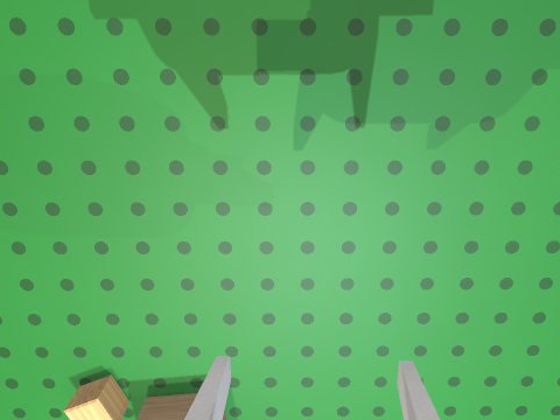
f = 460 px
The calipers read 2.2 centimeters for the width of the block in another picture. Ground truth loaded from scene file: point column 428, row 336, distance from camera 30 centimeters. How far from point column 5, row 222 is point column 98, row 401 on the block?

12.4 centimeters

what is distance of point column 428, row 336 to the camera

30 centimeters

